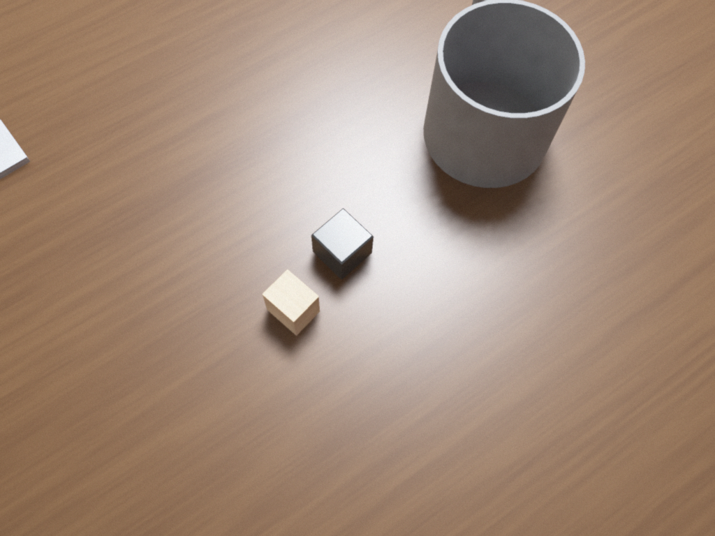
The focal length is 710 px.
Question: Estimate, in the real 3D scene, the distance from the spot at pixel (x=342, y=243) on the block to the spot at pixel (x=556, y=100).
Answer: approx. 0.18 meters

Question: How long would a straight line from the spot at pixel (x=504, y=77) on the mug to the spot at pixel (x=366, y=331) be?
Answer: approx. 0.21 meters

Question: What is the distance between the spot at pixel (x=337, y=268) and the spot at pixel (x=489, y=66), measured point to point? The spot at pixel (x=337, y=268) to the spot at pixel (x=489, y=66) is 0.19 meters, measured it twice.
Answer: 0.19 meters

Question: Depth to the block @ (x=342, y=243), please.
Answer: approx. 0.45 meters

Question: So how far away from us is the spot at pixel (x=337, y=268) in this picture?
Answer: approx. 0.46 meters

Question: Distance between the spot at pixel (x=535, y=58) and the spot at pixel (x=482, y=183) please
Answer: approx. 0.09 meters

